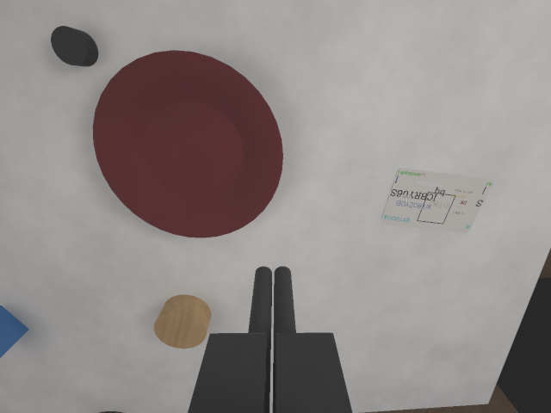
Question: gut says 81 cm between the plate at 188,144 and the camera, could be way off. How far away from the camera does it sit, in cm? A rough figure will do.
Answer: 21 cm

